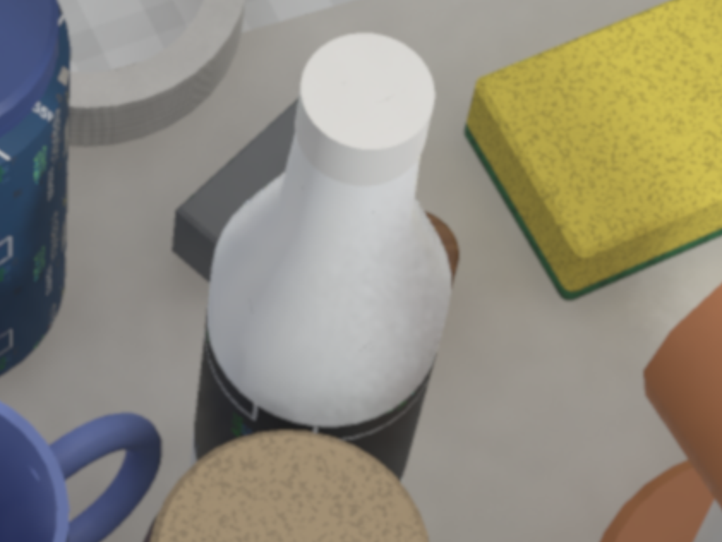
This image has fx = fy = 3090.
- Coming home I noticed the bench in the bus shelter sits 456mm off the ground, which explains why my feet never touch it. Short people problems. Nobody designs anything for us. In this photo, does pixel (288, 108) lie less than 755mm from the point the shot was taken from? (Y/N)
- N
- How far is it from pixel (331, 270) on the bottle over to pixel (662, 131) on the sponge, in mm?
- Roughly 220mm.
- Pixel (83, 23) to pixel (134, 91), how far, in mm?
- 48mm
